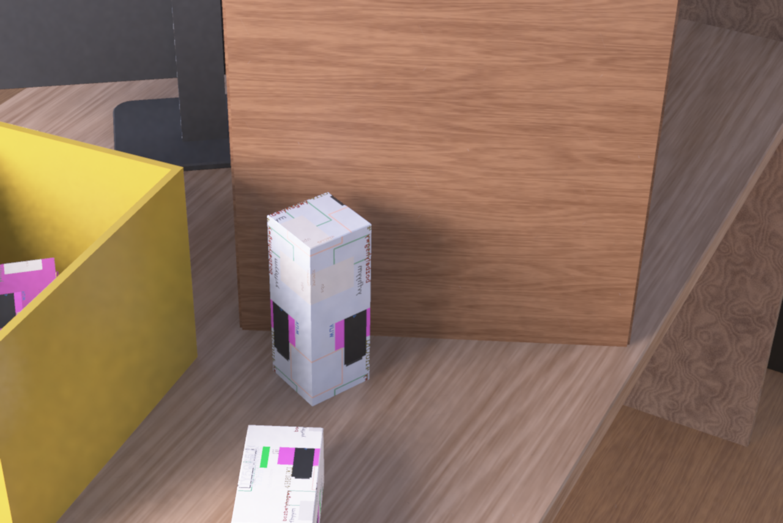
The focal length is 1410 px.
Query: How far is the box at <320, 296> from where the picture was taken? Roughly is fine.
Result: 128 cm
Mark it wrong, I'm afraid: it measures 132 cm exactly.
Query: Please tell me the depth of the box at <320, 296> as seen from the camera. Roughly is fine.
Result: 132 cm
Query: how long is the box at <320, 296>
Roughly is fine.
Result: 20 cm
